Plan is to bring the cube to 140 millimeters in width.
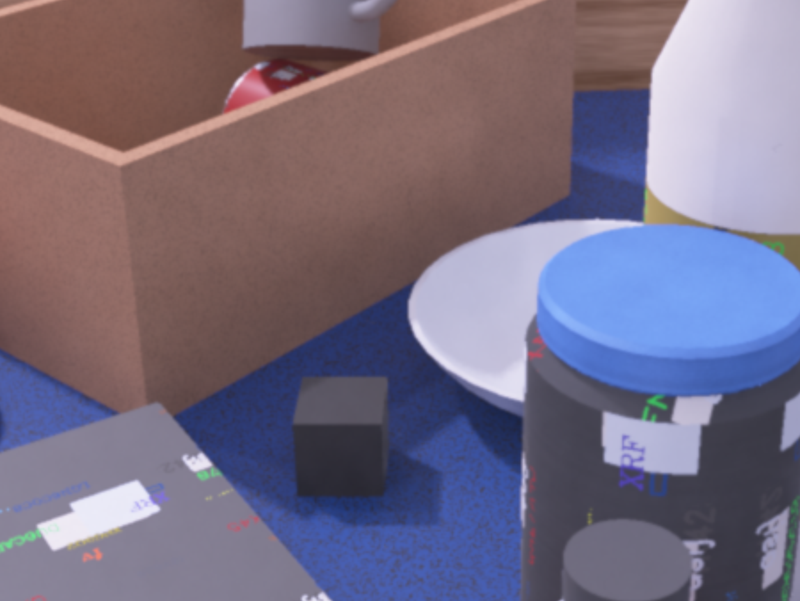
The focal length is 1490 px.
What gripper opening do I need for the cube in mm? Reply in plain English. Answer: Measured across, the cube comes to 36 millimeters.
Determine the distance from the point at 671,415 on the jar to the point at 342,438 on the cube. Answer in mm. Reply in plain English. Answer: The distance from the point at 671,415 on the jar to the point at 342,438 on the cube is 209 millimeters.
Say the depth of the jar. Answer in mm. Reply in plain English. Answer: The camera sees the jar at a depth of 392 millimeters.
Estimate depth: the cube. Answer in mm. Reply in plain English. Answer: Measured from the camera, the cube is 569 millimeters away.
